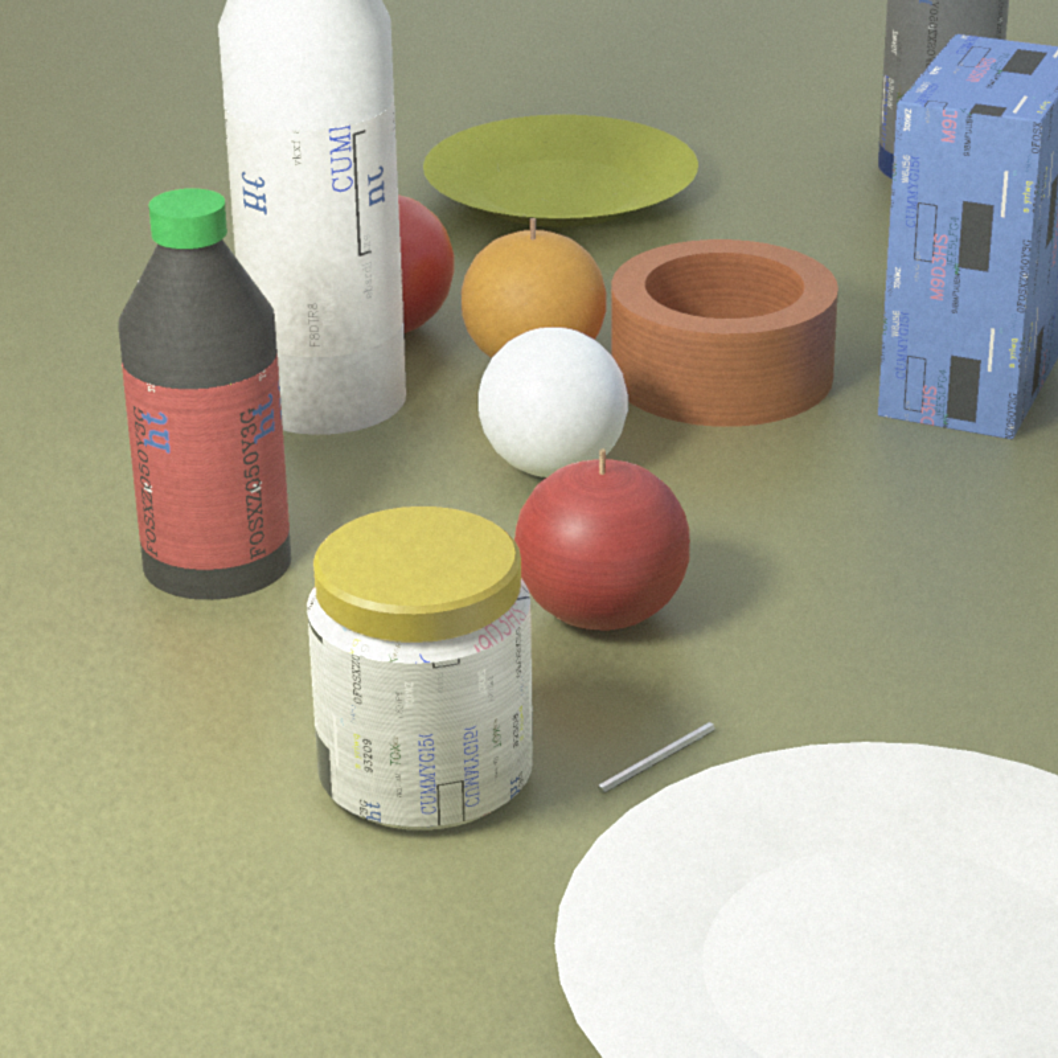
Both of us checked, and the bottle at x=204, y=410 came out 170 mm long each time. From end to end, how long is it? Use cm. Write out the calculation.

Physical size ≈ 17.0 cm, as given
No estimate is needed, so the answer is 17.0 cm.
